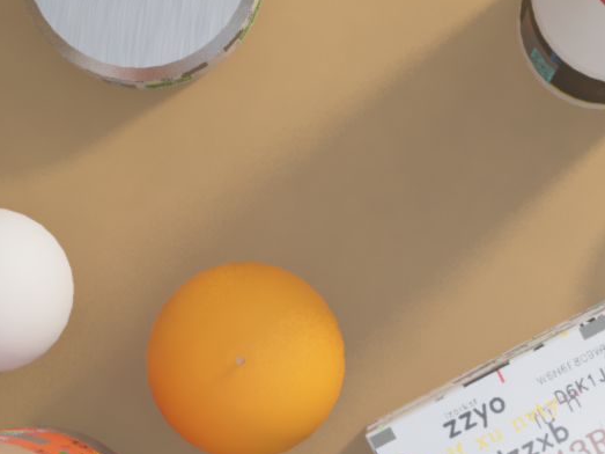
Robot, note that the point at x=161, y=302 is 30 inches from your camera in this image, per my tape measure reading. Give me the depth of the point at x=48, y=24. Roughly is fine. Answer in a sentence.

It's 29 inches away.

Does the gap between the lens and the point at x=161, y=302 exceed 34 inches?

no

